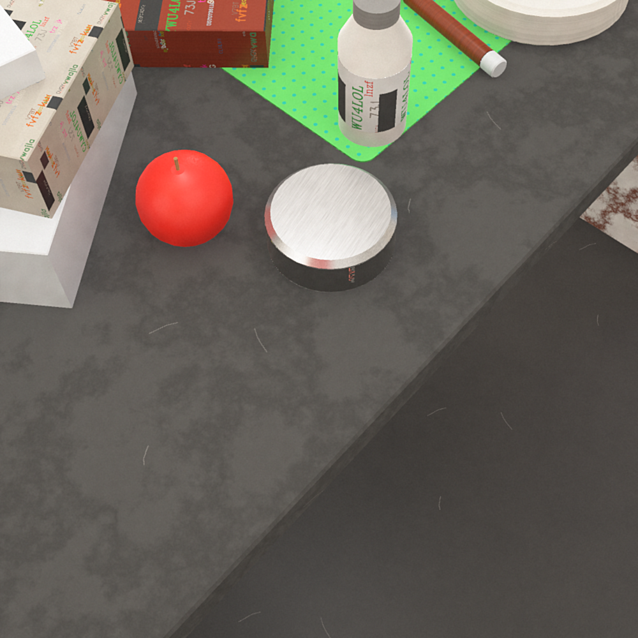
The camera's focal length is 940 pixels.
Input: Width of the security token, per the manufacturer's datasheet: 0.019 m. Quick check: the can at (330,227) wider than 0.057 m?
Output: Yes.
